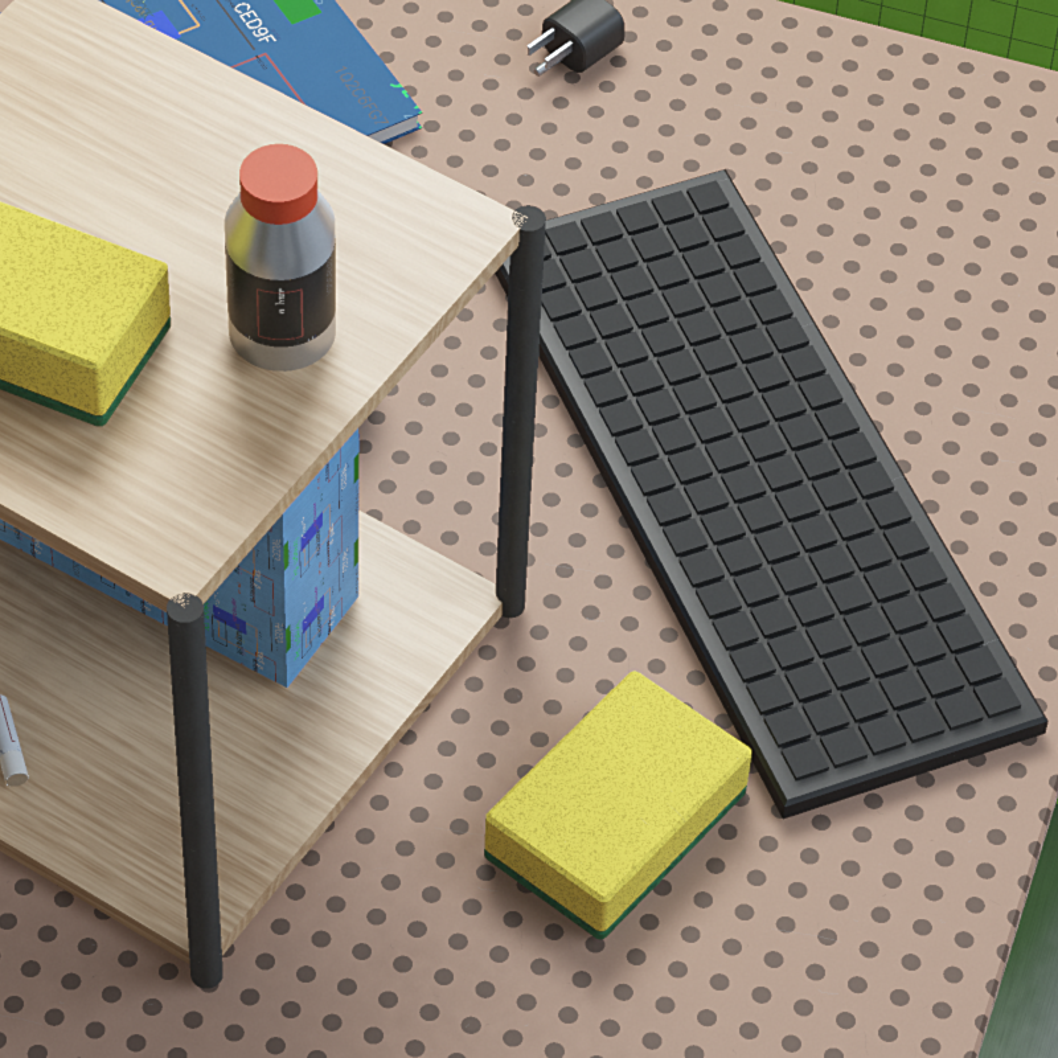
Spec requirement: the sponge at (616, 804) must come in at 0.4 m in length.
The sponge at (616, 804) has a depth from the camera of 1.76 m.
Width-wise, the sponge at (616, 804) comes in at 0.07 m.
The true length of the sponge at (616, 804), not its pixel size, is 0.11 m.
